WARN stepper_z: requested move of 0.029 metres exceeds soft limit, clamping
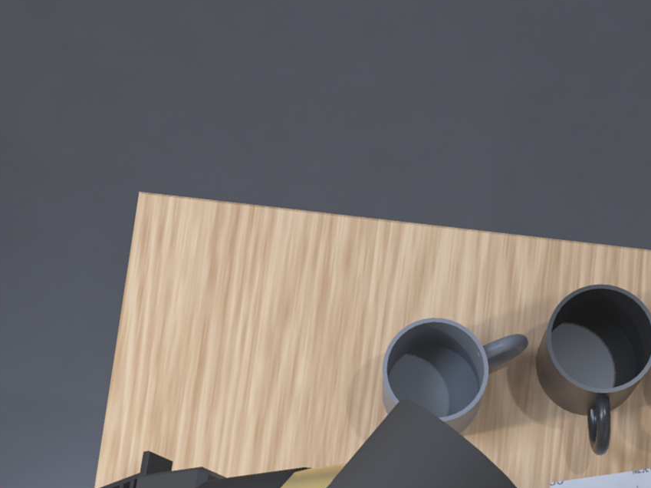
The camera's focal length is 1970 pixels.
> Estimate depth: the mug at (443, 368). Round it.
1.5 metres
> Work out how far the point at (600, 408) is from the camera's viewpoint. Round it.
1.4 metres
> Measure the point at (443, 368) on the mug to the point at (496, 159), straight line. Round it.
1 metre
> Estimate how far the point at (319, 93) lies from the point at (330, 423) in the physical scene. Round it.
1 metre
